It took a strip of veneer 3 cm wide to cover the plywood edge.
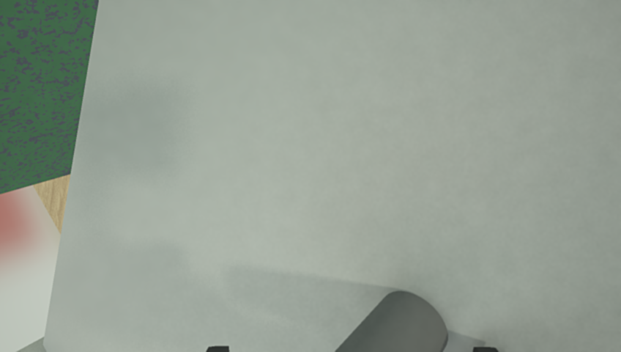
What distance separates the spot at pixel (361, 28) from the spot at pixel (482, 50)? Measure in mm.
30

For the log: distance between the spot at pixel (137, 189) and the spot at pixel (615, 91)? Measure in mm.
209

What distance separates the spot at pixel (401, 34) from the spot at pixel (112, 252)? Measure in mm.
263

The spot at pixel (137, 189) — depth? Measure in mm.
211

